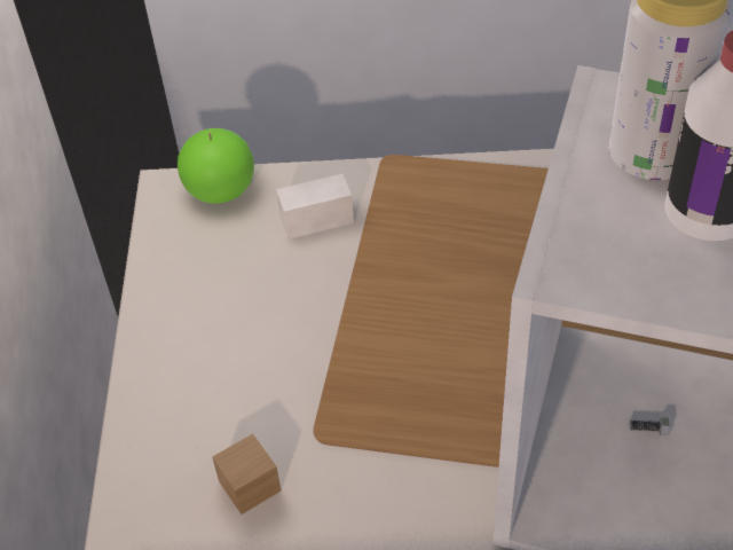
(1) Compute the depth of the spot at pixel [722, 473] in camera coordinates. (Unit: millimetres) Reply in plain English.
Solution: Somewhere near 1011 mm.
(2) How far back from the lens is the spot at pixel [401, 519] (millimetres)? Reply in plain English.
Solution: 1014 mm, roughly.
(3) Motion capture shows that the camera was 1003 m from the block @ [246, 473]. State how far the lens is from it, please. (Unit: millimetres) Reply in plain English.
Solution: Roughly 1003 mm. The 1003 m figure must have the wrong number or unit.
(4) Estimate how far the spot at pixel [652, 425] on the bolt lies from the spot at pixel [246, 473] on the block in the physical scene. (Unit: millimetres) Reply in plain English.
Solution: The distance is about 364 mm.
